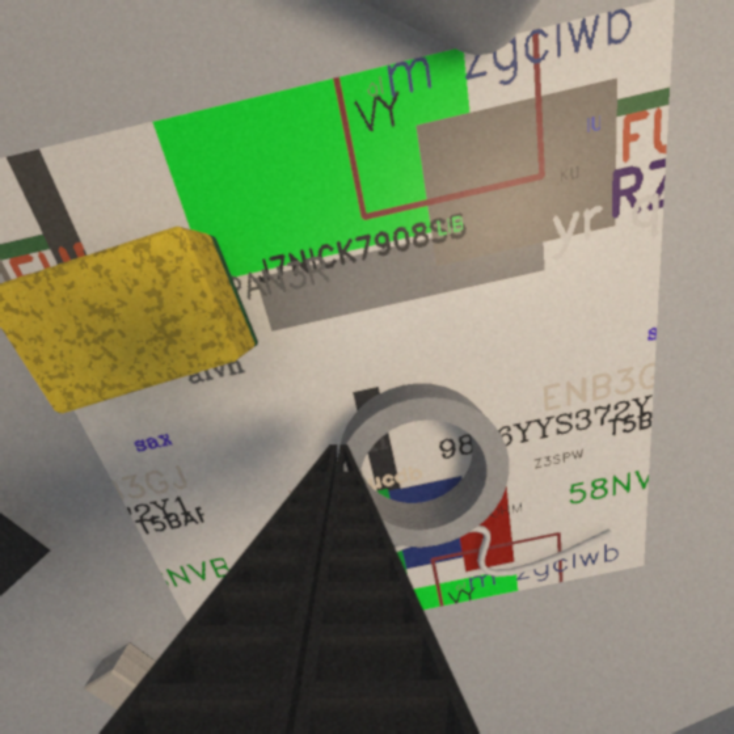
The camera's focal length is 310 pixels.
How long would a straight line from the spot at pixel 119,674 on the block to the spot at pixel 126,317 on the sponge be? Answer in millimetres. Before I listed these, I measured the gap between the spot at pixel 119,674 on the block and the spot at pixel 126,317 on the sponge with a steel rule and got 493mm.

493mm

